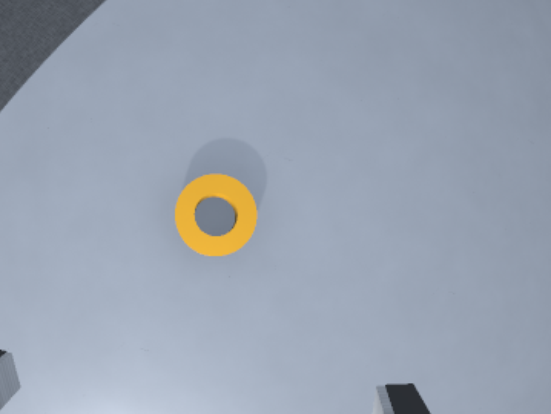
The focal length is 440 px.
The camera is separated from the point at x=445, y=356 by 36.4cm.
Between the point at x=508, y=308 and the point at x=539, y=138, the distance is 18.8cm.
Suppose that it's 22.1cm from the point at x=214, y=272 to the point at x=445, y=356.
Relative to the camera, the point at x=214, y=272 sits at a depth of 33.5cm.
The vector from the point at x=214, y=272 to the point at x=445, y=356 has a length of 22.1cm.
